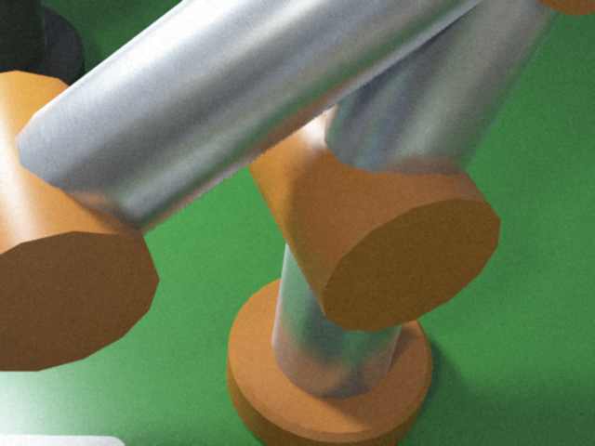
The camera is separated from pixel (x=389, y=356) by 596 mm.
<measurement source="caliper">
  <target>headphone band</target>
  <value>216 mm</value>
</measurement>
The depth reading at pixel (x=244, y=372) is 608 mm.
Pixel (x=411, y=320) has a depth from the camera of 530 mm.
